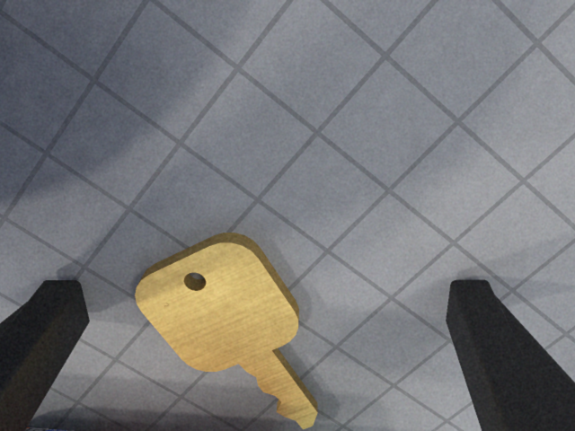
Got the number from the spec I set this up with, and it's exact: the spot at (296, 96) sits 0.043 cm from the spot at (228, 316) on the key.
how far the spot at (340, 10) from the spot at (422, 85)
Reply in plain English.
Around 0.017 m, point to point.
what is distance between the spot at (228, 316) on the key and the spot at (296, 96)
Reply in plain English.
It looks closer to 0.043 m, so I'd double-check that 0.043 cm.
